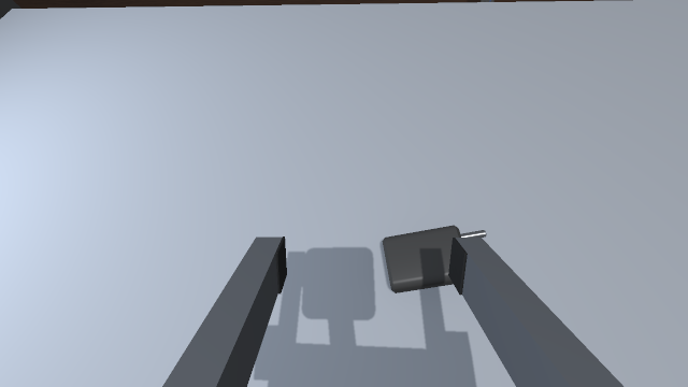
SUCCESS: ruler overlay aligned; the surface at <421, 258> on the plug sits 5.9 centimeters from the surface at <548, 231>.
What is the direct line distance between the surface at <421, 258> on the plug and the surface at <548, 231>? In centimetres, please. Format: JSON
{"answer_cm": 5.9}
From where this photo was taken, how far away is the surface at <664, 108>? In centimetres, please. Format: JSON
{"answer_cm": 15.8}
